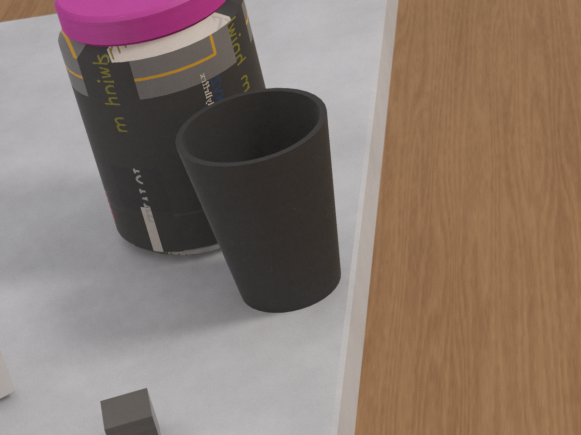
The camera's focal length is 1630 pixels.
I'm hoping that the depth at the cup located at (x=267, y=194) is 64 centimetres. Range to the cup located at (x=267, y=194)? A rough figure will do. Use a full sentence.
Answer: The depth of the cup located at (x=267, y=194) is 68 centimetres.
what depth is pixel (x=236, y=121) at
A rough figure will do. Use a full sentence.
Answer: Measured from the camera, pixel (x=236, y=121) is 73 centimetres away.
